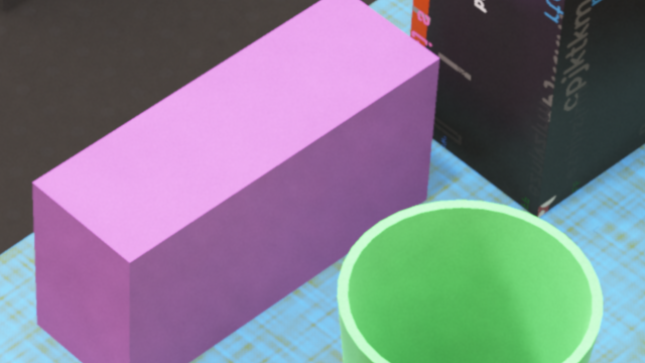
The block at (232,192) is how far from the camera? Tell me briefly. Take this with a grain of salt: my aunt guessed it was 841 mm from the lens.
Estimated at 1056 mm.
